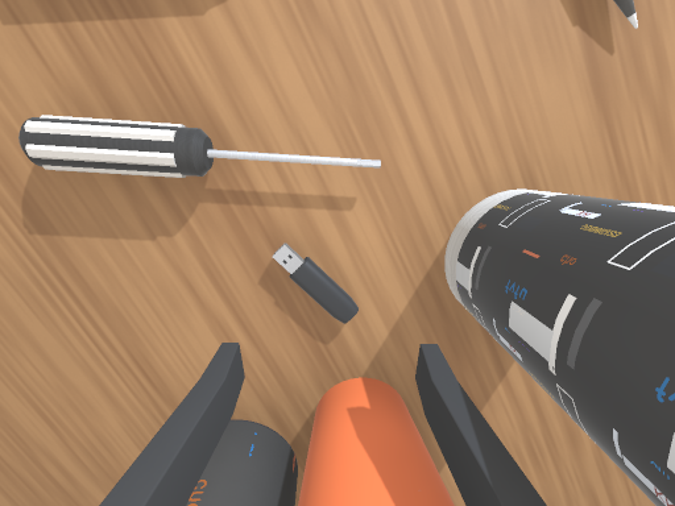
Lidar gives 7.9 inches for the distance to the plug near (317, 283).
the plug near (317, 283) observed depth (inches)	7.9
